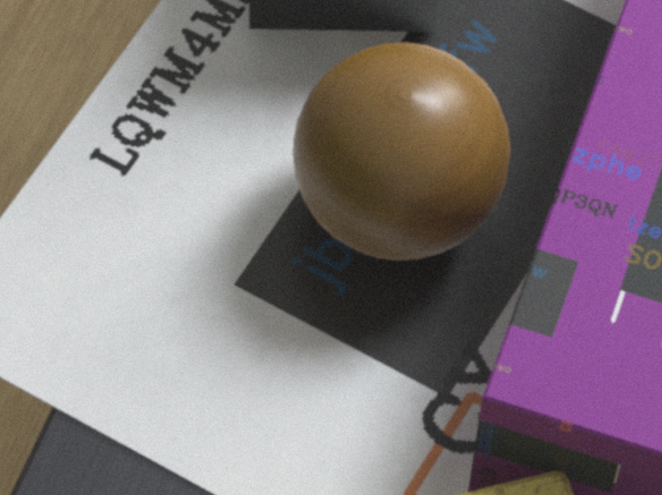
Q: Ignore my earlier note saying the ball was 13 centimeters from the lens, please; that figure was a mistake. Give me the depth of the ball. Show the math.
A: True size ≈ 5.5 cm
Edge pixels: (294, 151), (509, 151)
Size in the image = 509 − 294 = 215 px
Focal length ≈ 3200 px
Depth = focal length × true size / size in the image = 3200 × 5.5 / 215 = 81.9 cm
